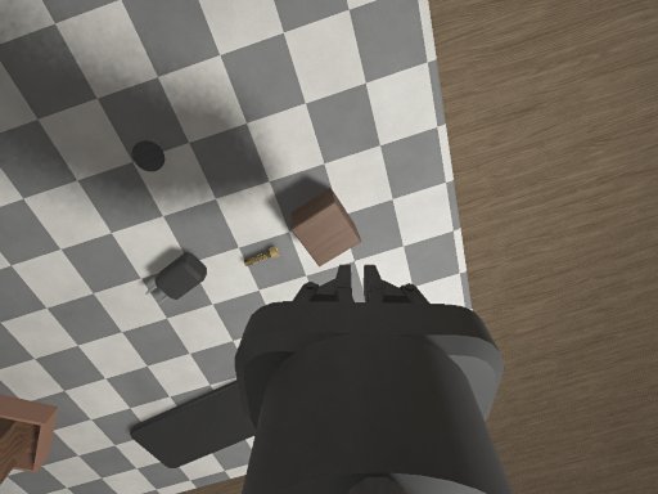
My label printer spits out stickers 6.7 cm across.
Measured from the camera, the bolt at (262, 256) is 28.2 cm away.
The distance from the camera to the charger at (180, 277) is 26.7 cm.
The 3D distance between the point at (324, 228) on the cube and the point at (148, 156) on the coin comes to 13.8 cm.
